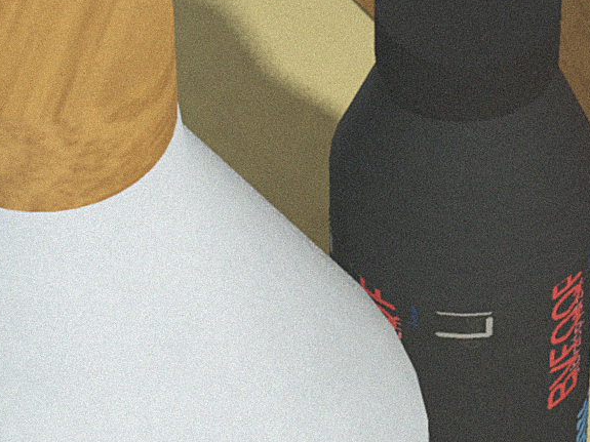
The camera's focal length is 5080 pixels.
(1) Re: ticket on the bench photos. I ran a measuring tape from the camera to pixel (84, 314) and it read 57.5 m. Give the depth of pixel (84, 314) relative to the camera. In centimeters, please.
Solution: That 57.5 m doesn't fit this picture. I'd estimate 57.5 cm.
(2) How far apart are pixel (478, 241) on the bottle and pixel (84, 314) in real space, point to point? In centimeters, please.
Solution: 25.6 cm.
